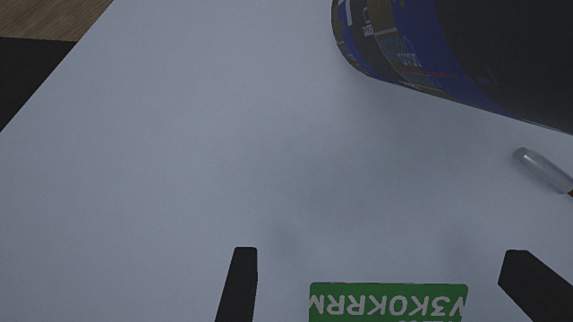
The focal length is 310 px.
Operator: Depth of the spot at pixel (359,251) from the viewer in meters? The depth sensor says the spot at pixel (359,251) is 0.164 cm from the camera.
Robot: 0.164 cm can't be right. It looks like about 0.164 m.
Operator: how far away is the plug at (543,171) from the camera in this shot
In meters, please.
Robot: Roughly 0.137 m
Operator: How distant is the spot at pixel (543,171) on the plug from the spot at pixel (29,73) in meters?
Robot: Roughly 0.645 m
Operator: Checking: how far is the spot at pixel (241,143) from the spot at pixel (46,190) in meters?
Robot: Roughly 0.101 m
